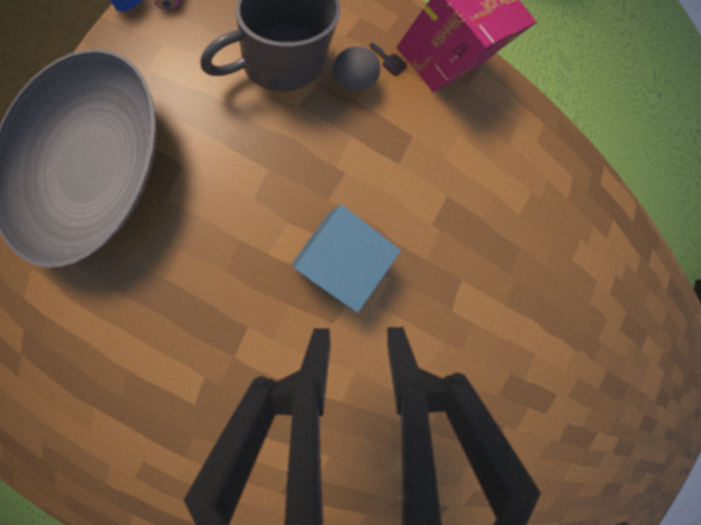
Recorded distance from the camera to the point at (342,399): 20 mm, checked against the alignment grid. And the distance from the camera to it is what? That 20 mm doesn't fit this picture. I'd estimate 302 mm.
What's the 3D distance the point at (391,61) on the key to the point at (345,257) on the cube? About 208 mm
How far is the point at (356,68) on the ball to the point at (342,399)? About 297 mm
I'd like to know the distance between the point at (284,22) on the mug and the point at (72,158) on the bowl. About 240 mm
